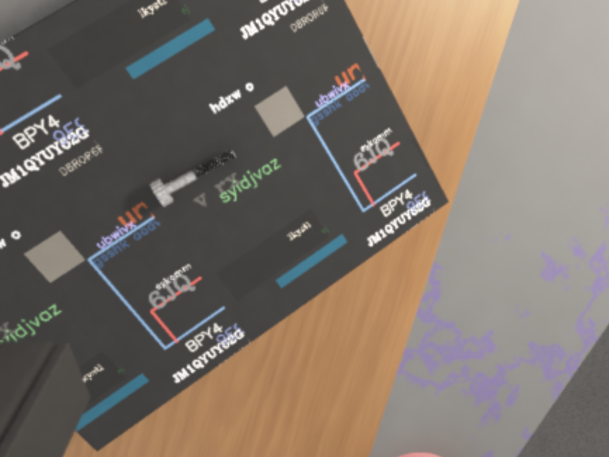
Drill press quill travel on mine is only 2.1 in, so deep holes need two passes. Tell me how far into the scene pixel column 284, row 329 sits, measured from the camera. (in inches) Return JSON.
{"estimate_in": 14.2}
